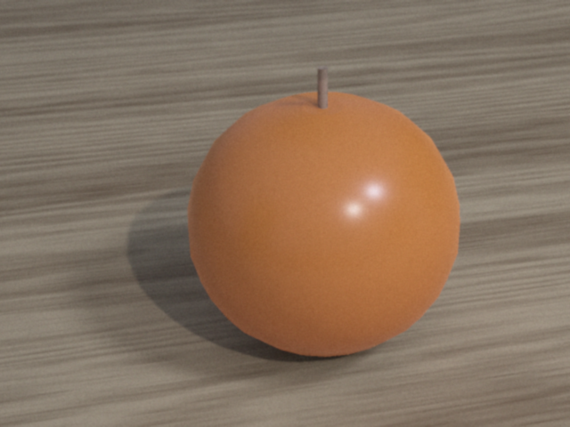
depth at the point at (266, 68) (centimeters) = 44
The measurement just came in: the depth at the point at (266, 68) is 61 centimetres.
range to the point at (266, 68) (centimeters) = 61
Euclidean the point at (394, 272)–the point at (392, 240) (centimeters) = 1
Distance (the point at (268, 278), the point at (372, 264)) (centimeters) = 3
